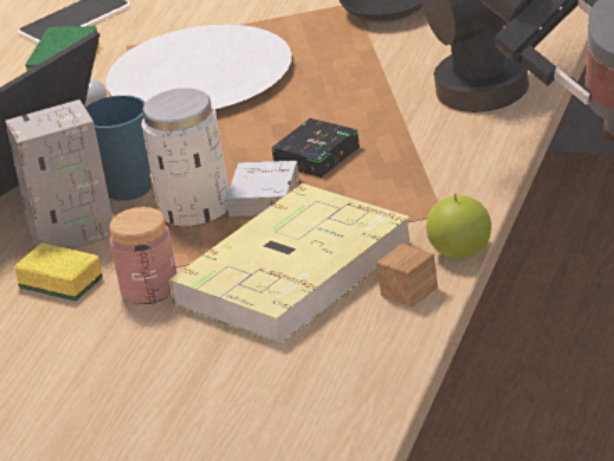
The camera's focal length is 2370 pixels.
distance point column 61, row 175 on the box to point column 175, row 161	0.4 feet
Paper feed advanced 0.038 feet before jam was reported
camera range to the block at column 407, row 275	8.6 feet
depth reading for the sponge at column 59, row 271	9 feet
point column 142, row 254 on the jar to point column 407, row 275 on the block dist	1 foot
